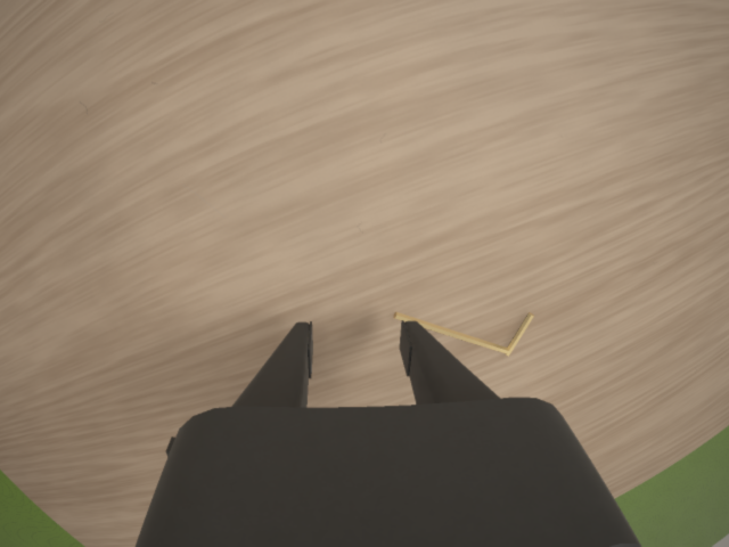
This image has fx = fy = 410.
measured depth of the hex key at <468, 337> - 18 centimeters.
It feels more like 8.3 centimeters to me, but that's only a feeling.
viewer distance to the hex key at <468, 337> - 18 centimeters.
